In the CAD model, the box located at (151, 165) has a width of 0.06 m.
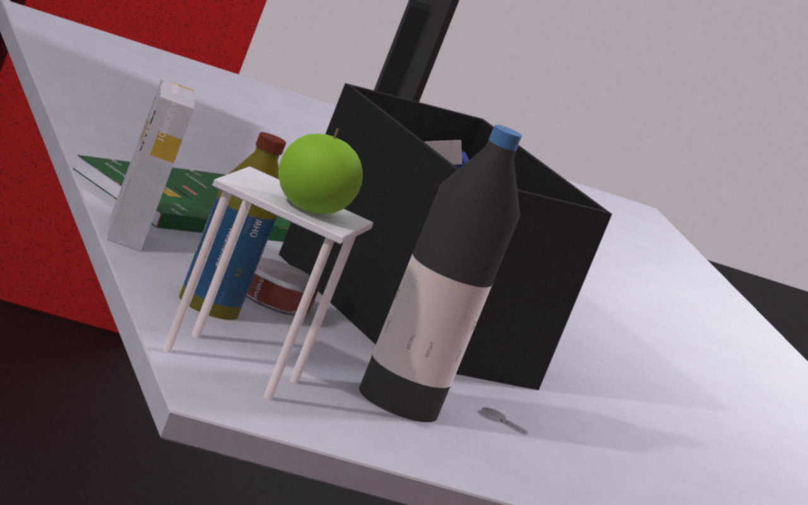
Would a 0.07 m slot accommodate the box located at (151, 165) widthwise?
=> Yes
